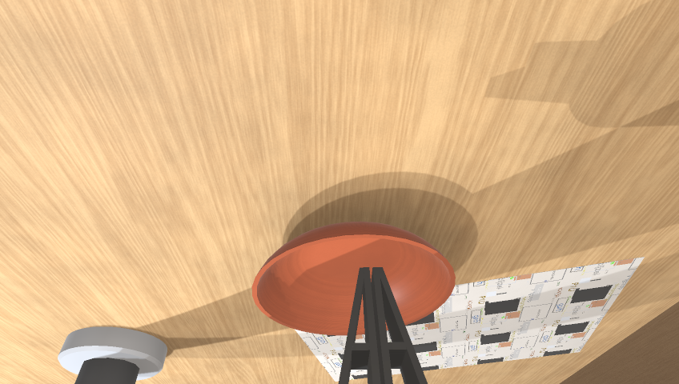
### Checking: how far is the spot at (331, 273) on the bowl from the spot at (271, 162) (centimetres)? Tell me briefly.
Close to 11 cm.

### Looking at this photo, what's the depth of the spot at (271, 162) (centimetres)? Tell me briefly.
20 cm.

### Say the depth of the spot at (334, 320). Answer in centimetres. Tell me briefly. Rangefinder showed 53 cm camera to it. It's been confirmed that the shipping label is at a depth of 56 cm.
53 cm.

